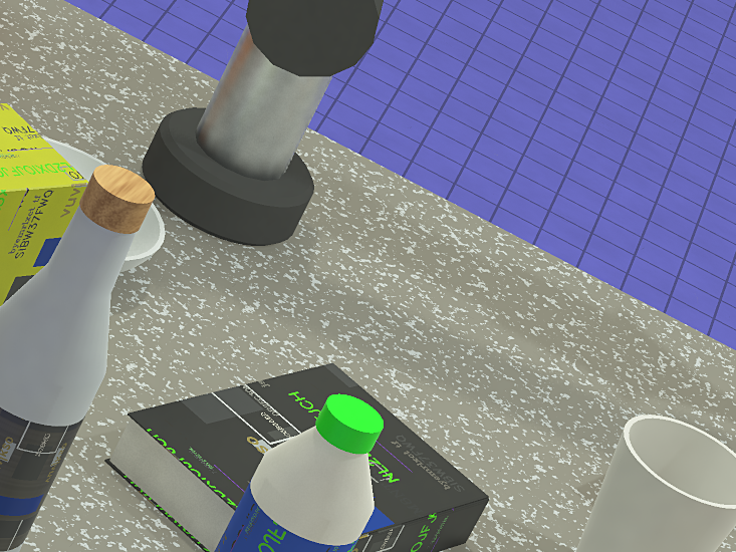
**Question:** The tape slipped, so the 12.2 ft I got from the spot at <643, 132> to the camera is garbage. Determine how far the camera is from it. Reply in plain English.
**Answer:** Maybe 14.6 ft.

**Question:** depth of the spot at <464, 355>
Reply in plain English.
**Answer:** The camera is 7.8 ft from the spot at <464, 355>.

